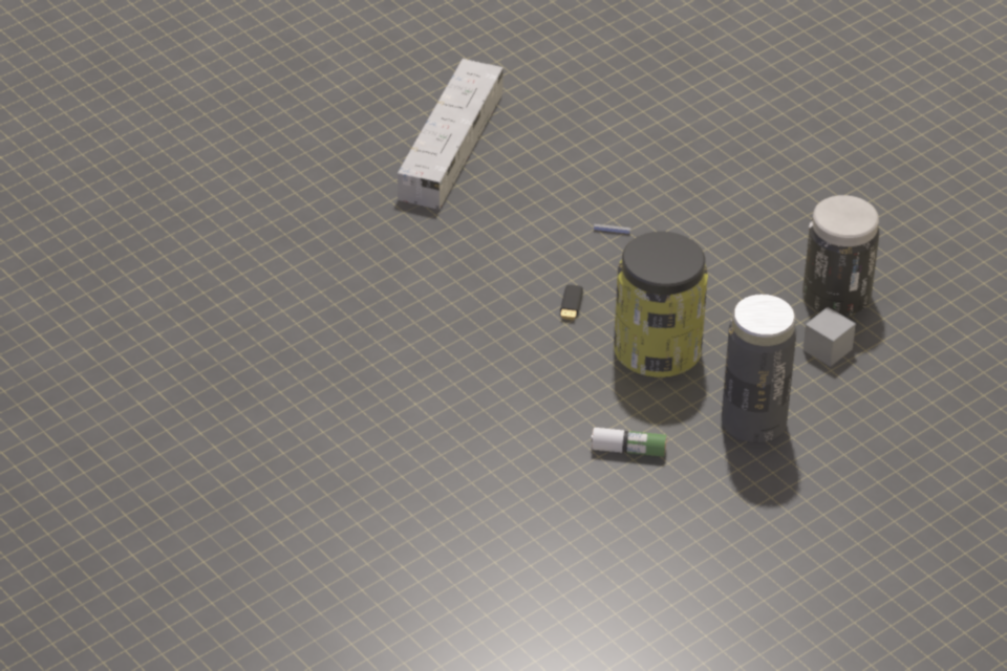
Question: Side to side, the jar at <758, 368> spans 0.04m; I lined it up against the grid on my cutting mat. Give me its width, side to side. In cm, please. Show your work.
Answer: Real size = 4.0 cm (given)
Answer: 4.0 cm
